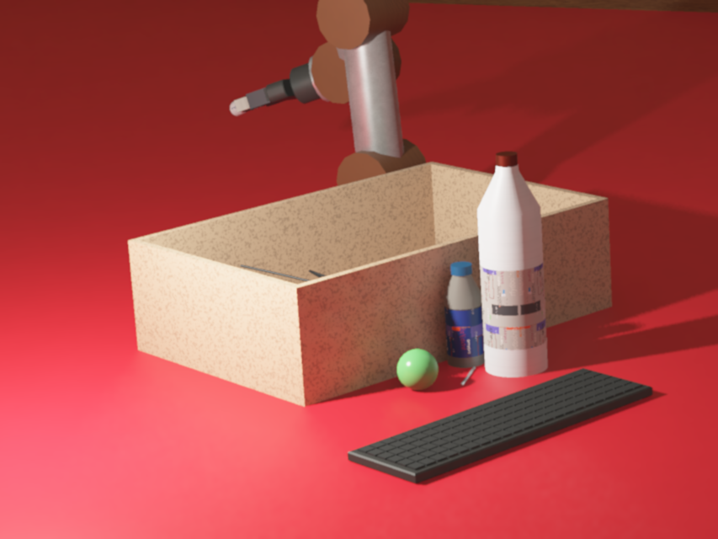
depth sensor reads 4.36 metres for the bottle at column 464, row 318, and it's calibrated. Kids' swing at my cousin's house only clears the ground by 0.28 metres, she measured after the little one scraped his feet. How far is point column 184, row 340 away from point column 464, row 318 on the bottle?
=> 0.53 metres
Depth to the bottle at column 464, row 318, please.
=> 4.36 metres
